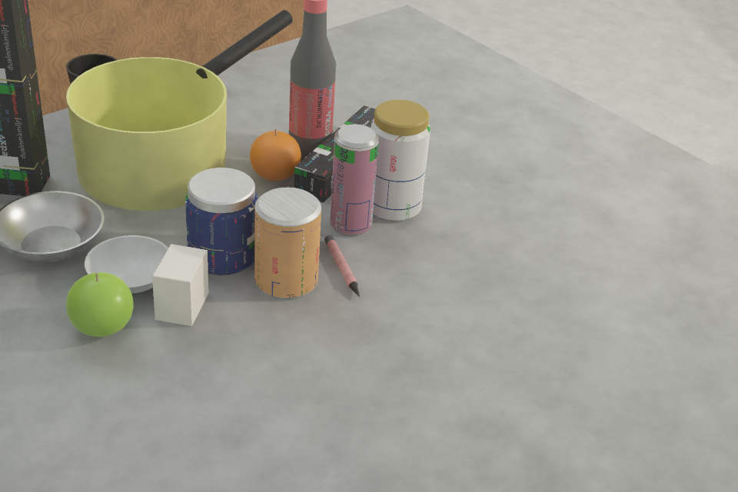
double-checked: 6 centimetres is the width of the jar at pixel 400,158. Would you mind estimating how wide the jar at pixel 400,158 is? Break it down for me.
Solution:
True size ≈ 6.0 cm (as stated)
So the width is 6.0 cm.
